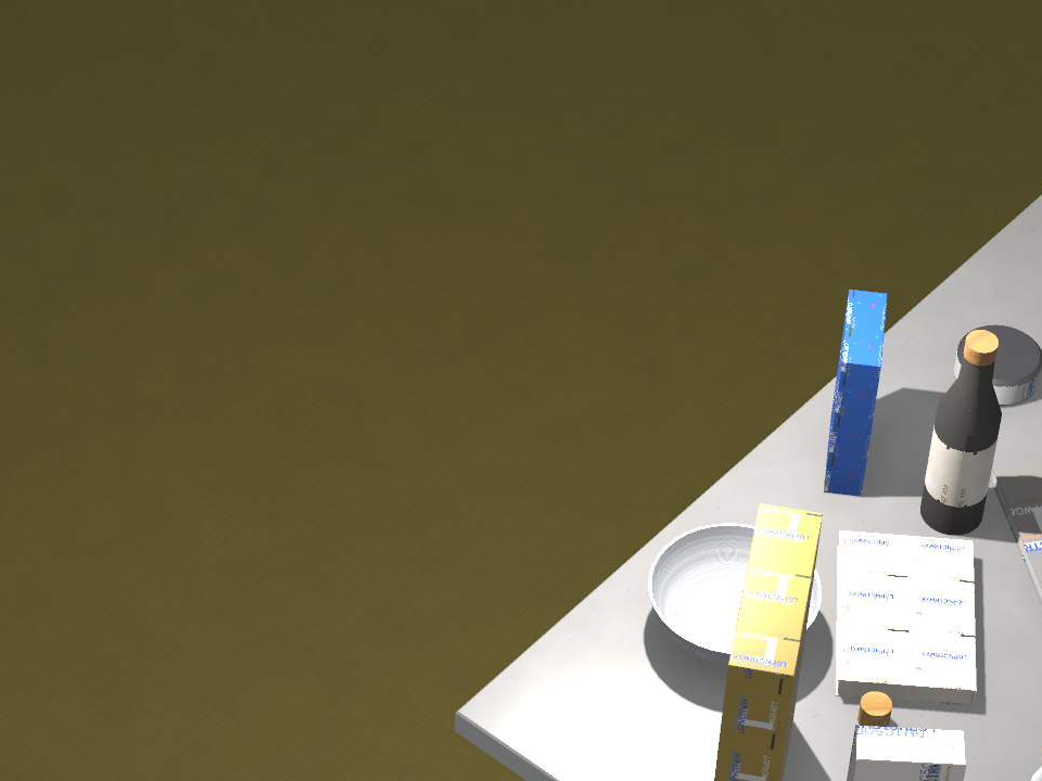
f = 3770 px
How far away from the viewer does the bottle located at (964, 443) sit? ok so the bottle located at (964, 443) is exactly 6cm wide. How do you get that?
Real size ≈ 6.0 cm (as stated)
Endpoints: (933, 426), (996, 437)
Size in pixels = √((996 - 933)² + (437 - 426)²) = 64 px
Distance = focal length · real size / size in pixels = 3770 · 6.0 / 64 = 353.4 cm
